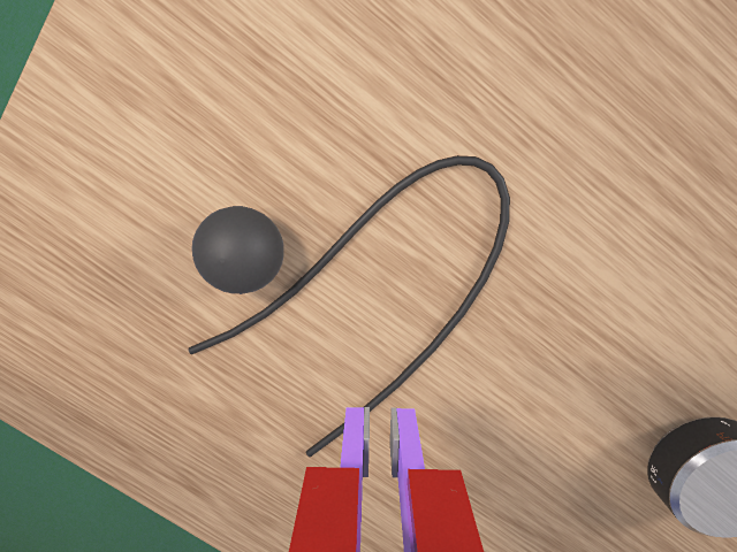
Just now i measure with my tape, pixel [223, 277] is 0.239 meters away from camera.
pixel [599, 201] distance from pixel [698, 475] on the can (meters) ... 0.206
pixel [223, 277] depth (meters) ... 0.239
